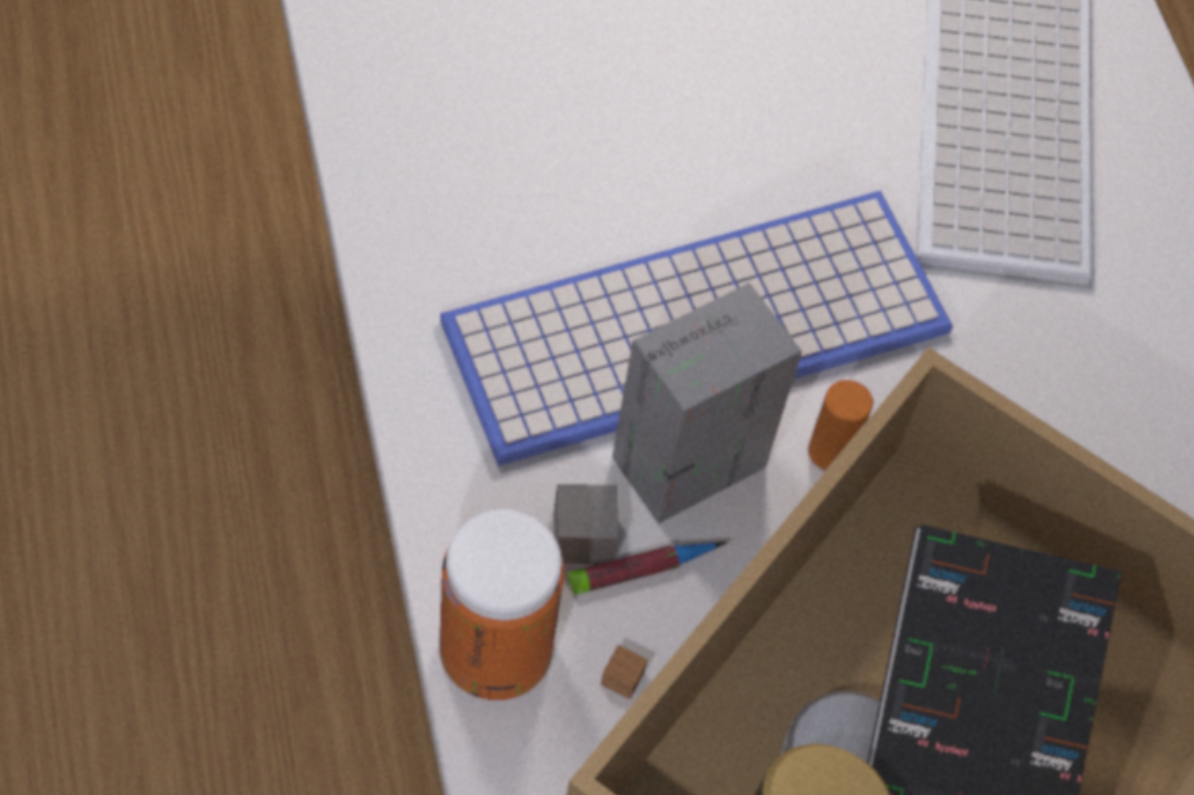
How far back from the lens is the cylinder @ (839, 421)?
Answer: 1.48 meters.
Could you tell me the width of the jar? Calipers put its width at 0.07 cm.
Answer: I think there's been a mix-up: it looks like 0.07 meters, not 0.07 cm.
